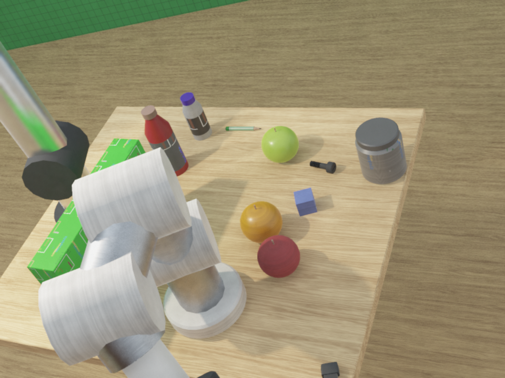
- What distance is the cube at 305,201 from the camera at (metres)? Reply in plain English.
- The z-distance from the camera to the cube at 305,201 is 1.26m.
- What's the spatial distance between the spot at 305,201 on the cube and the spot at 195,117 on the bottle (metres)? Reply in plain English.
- Straight-line distance, the spot at 305,201 on the cube to the spot at 195,117 on the bottle: 0.36m.
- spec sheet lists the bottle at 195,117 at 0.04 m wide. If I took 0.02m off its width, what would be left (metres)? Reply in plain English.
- That would be 0.02m.
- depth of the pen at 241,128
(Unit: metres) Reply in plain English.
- The scene depth at the pen at 241,128 is 1.39m.
